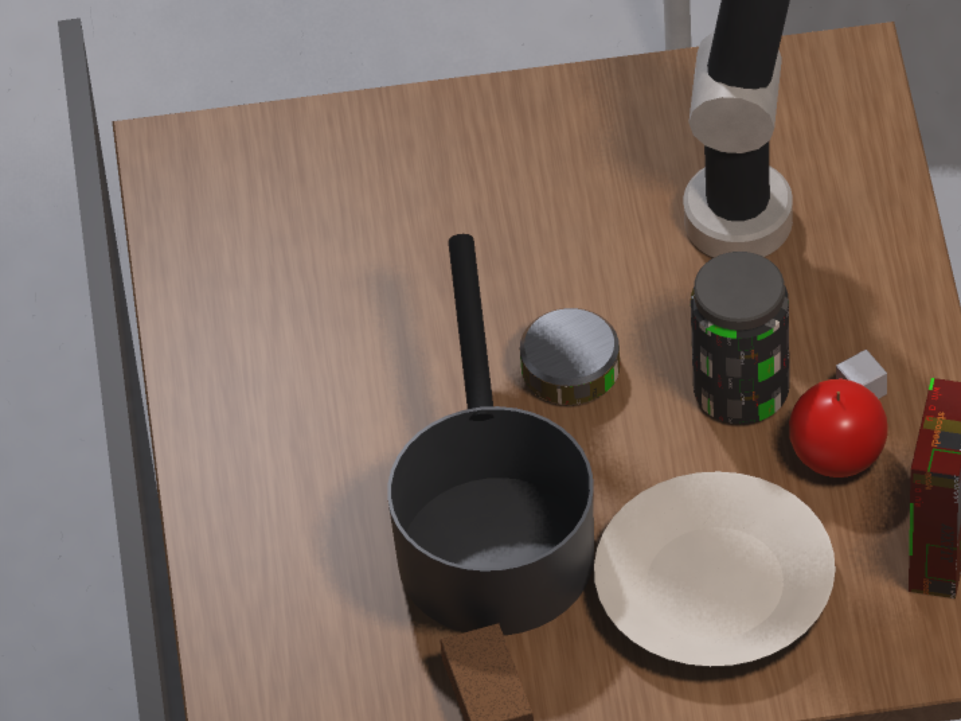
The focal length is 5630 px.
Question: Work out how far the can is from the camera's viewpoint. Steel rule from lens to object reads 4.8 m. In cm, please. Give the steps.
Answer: Depth = 480.0 cm (your figure)
There's nothing to calculate: the depth is 480.0 cm.
